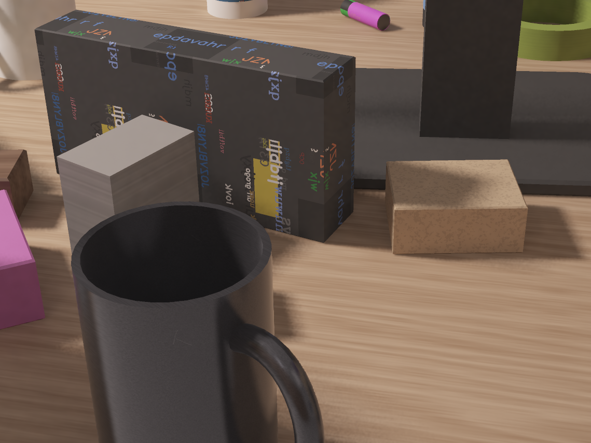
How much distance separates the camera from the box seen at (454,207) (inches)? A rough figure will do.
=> Roughly 20 inches.
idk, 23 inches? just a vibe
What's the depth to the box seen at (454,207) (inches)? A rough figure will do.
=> Looks like 20 inches.
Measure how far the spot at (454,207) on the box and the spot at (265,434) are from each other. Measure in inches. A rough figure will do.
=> Straight line: 8 inches.
